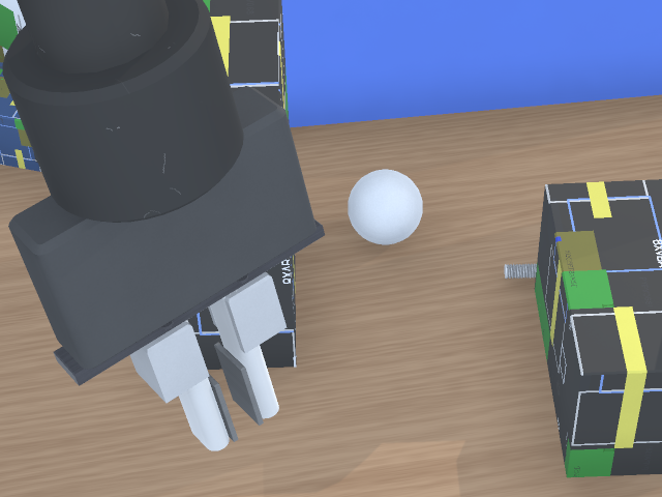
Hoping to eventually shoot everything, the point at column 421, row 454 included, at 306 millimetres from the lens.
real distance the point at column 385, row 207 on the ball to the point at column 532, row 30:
145 millimetres
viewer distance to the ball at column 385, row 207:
806 millimetres
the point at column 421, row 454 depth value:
738 millimetres
